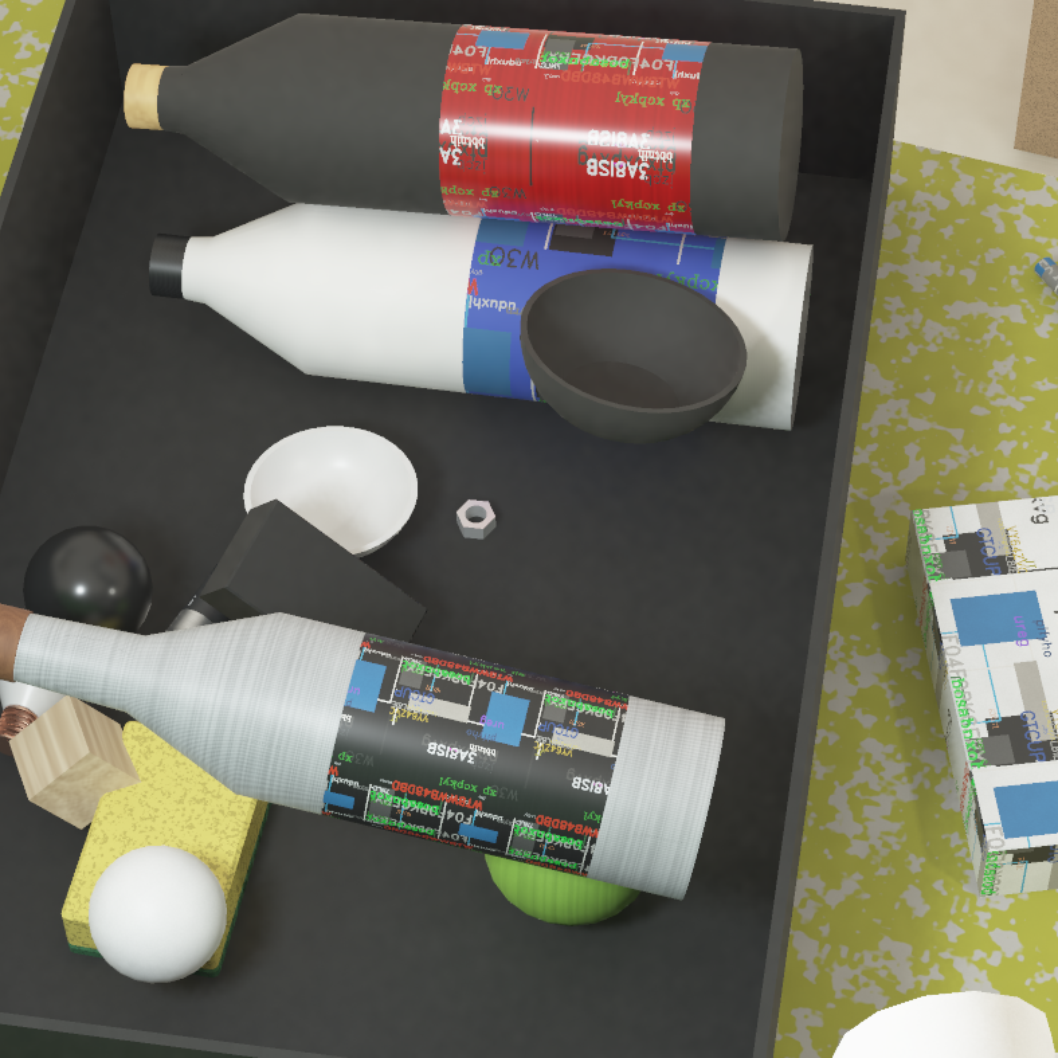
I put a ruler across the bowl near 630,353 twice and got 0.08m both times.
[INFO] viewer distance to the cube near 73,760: 1.22m
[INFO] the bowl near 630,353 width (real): 0.08m
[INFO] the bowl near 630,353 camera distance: 1.31m
